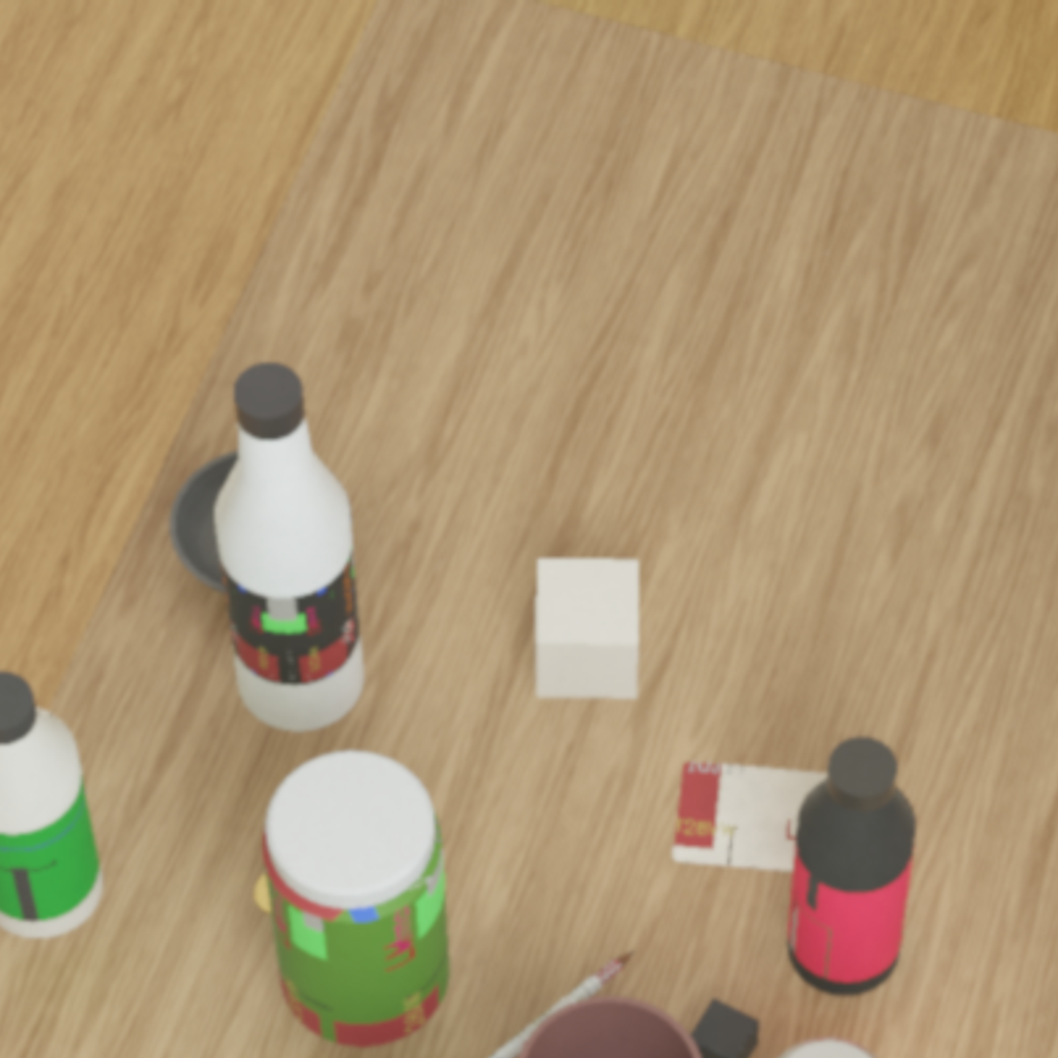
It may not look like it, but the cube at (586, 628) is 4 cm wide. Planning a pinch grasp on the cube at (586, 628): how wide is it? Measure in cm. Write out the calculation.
True size: about 4.0 cm (your figure)
So the width is 4.0 cm.
